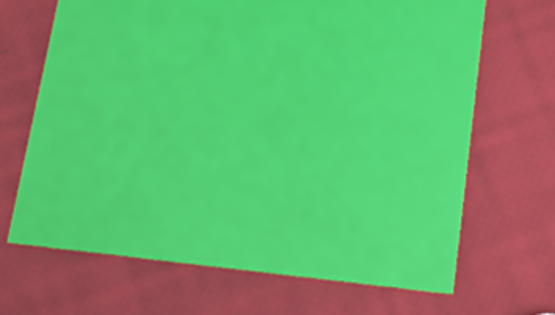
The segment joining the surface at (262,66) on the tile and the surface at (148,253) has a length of 0.05m.
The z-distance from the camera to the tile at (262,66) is 0.29m.
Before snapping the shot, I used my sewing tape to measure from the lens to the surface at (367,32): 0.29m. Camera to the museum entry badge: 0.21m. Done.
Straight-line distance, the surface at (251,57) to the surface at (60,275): 0.07m.
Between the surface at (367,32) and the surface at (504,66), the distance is 0.04m.
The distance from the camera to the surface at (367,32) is 0.29m.
